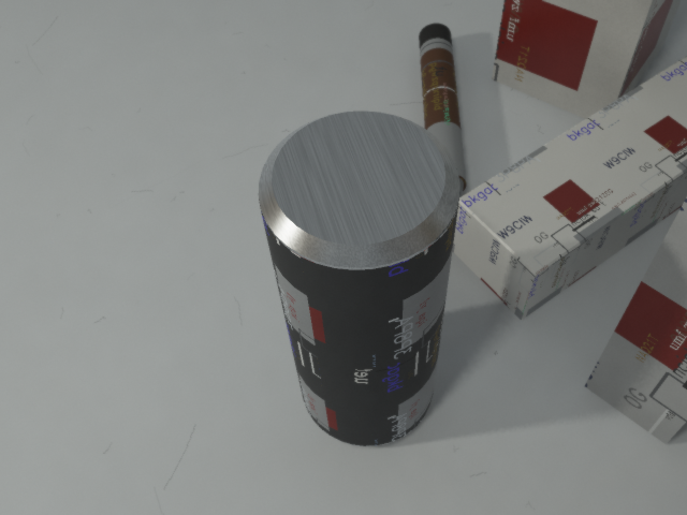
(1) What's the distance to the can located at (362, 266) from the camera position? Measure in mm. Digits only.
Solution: 181
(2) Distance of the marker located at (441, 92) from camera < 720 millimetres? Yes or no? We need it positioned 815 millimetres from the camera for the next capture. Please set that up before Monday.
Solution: Yes
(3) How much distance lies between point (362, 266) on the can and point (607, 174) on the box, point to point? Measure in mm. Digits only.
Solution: 173
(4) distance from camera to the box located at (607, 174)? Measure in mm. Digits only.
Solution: 313
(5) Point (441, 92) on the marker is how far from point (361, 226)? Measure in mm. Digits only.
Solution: 207
